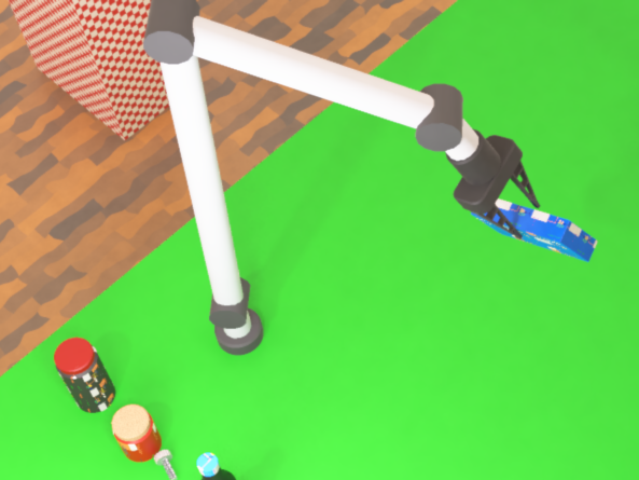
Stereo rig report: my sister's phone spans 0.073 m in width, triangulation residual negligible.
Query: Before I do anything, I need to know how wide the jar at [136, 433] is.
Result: About 0.06 m across.
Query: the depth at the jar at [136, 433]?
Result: It's about 2.17 m away.
